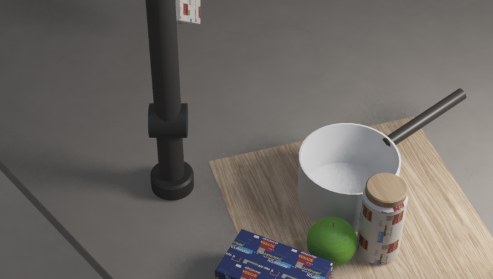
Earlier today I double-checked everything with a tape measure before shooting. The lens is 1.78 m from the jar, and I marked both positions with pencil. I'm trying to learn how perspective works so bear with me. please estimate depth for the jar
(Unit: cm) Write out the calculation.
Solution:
Depth ≈ 178.0 cm (given)
Answer: 178.0 cm
